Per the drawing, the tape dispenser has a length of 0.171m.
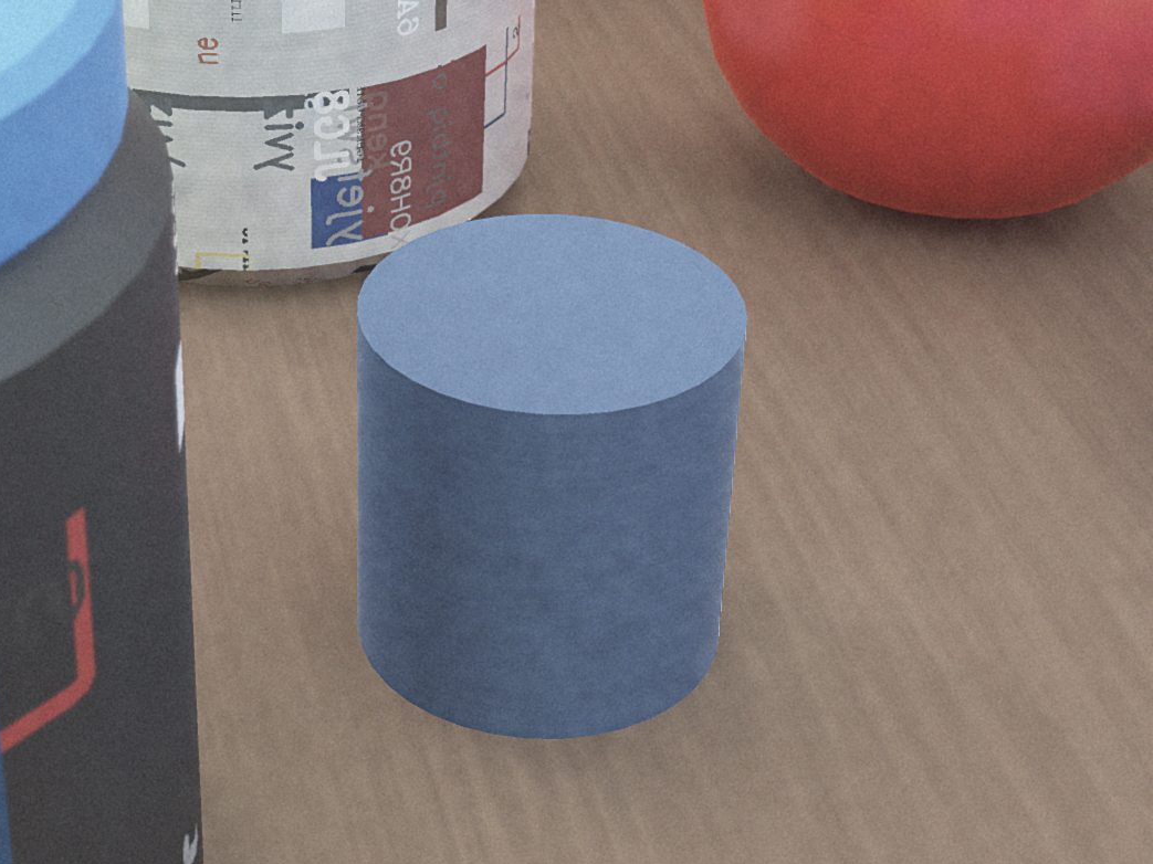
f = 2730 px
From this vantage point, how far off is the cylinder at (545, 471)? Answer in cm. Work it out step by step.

Real span ≈ 5.7 cm
Endpoints: (552, 214), (552, 738)
Span in the image = 738 - 214 = 524 px
Depth = focal length * real span / span in the image = 2730 * 5.7 / 524 = 29.7 cm
